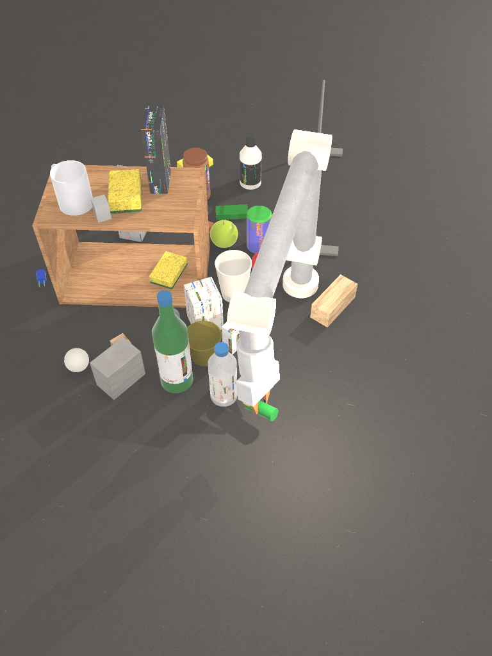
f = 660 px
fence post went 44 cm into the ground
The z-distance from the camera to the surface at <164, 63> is 240 cm.
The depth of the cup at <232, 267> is 169 cm.
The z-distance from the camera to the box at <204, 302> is 155 cm.
